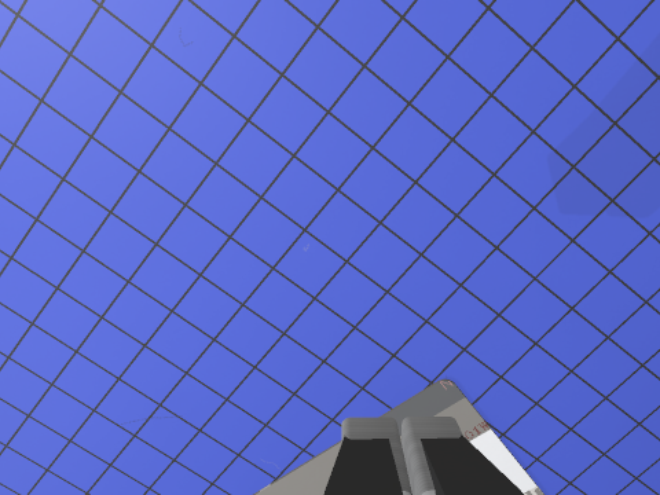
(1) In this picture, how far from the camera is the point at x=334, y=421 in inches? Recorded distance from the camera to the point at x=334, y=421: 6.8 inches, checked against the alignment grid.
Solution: 6.8
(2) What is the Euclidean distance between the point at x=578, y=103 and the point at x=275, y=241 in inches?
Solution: 2.9
